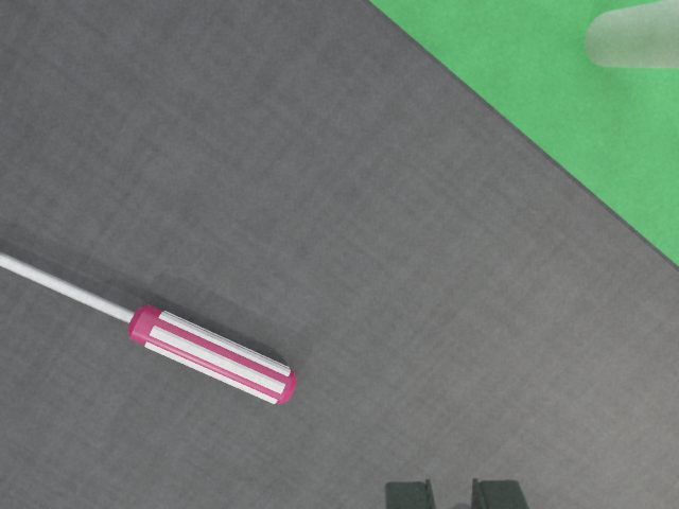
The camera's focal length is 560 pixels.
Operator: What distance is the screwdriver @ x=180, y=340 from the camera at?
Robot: 239 mm
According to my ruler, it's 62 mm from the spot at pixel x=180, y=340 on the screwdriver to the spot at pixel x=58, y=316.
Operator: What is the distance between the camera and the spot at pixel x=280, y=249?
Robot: 243 mm
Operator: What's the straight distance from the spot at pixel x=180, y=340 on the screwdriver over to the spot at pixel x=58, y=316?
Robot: 62 mm
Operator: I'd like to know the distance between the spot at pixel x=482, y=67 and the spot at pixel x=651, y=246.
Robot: 810 mm
